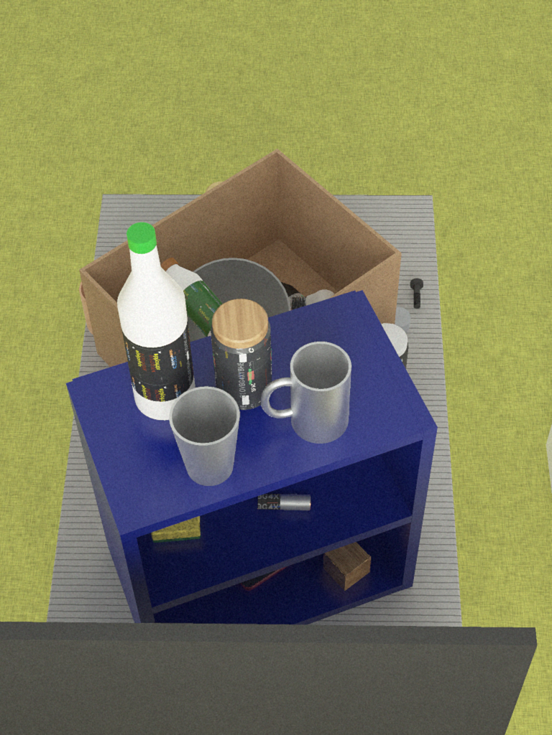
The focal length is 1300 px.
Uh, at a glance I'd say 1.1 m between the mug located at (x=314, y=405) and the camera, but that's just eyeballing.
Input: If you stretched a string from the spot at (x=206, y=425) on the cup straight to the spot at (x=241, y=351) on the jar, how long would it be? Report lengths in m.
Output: It comes to 0.1 meters.
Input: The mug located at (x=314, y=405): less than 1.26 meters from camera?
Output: No.
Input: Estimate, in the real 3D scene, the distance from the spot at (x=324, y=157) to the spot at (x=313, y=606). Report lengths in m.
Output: Somewhere around 2 meters.
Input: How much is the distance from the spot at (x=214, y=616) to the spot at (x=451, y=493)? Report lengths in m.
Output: About 0.42 meters apart.
